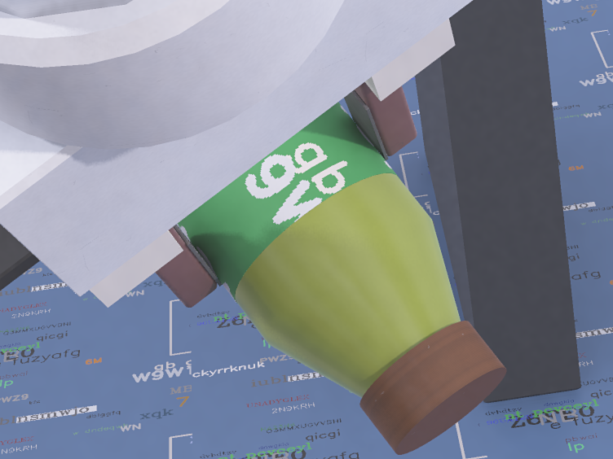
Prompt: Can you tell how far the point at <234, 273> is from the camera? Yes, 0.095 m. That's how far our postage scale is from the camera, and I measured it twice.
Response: ~0.49 m

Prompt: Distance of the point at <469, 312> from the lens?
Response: ~2.009 m

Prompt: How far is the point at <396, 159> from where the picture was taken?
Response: ~2.479 m

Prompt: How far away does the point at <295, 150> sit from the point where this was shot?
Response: ~0.485 m

